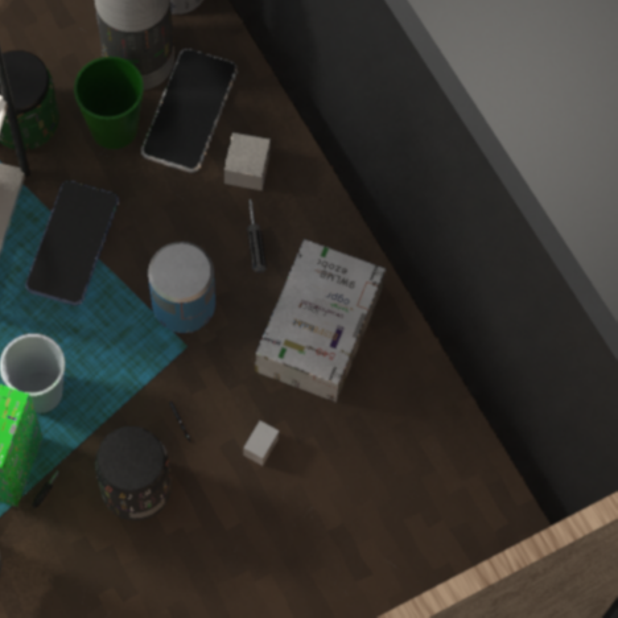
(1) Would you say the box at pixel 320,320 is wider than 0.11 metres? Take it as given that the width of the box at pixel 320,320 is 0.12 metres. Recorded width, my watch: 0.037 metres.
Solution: yes
